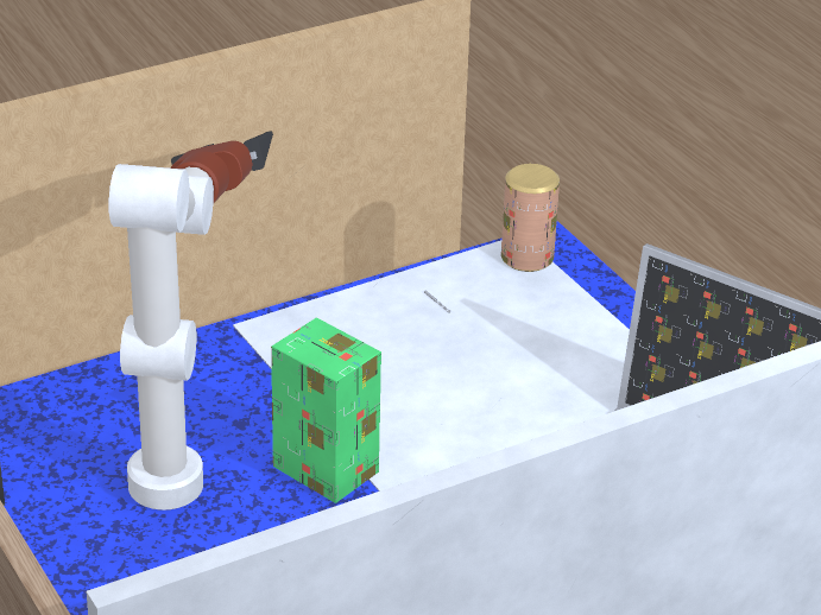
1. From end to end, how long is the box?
0.19 m
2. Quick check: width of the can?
0.06 m
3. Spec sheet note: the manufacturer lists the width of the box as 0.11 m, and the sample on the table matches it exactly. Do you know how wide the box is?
0.11 m
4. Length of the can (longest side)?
0.13 m
